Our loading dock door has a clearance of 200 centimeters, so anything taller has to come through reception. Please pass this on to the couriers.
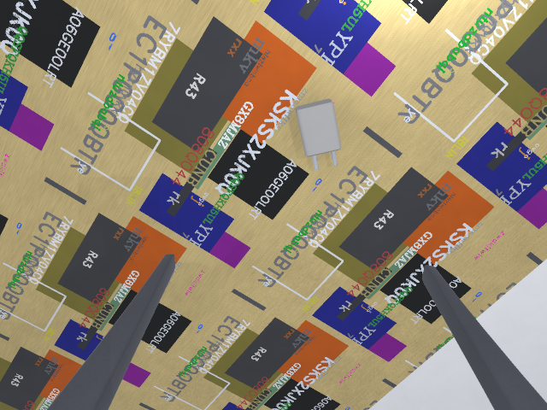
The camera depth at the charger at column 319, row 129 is 36 centimeters.
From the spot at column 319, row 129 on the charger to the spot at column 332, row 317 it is 24 centimeters.
